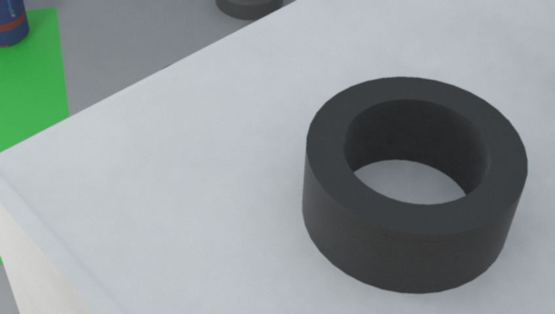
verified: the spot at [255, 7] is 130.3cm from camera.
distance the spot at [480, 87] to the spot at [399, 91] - 9.9cm
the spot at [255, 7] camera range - 130.3cm
